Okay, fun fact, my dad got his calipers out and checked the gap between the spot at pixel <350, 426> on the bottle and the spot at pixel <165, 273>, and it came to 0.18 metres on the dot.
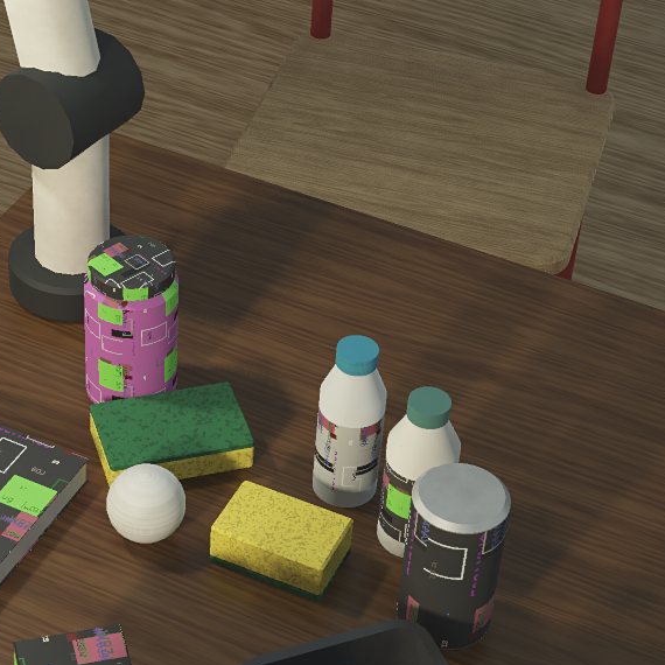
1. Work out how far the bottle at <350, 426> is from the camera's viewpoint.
Approx. 1.38 metres.
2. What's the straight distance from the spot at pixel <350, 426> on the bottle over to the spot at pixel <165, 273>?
0.18 metres.
